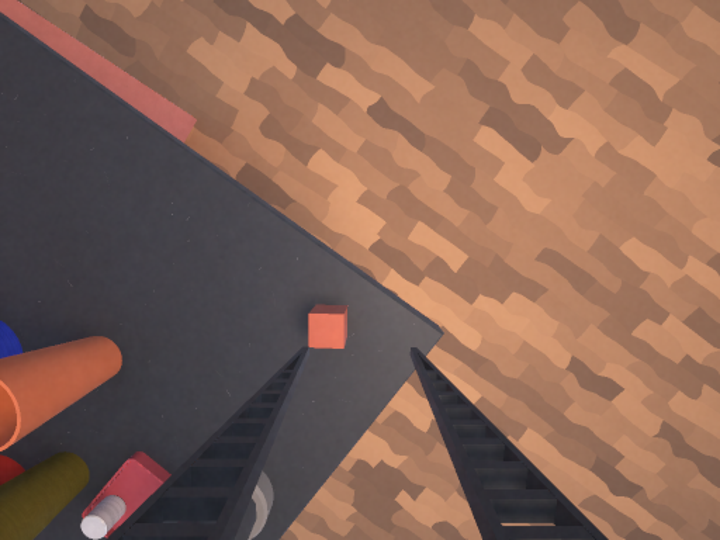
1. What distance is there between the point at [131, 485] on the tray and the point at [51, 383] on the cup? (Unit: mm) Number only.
176
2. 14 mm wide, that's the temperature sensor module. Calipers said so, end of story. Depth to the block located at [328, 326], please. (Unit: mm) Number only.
247
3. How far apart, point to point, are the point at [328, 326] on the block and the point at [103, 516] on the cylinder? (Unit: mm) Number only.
331
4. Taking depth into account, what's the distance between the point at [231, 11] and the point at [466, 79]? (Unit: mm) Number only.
738
